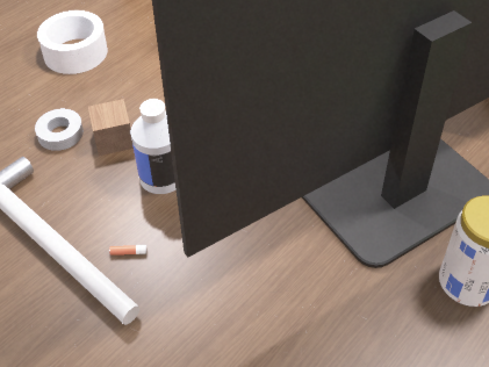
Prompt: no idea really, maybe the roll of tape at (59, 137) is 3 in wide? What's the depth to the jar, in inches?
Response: 27.8

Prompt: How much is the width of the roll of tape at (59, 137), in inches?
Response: 2.4

